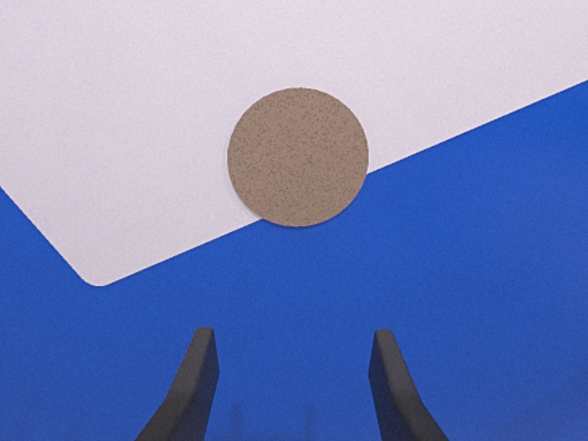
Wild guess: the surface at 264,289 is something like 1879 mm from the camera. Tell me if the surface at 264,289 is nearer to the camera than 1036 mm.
Yes.
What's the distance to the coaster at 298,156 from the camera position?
253 mm.
